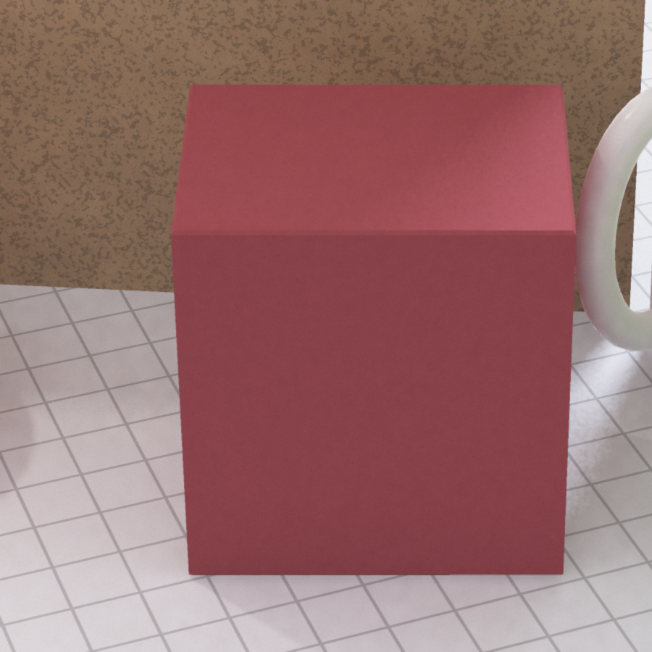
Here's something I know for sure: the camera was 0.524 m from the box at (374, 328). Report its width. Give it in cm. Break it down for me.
Distance from the camera = 52.4 cm (from the question)
Edge pixels: (176, 329), (571, 329)
Size in pixels = 571 - 176 = 395 px
Focal length ~ 2930 px
True size = distance from the camera * size in pixels / focal length = 52.4 * 395 / 2930 = 7.1 cm
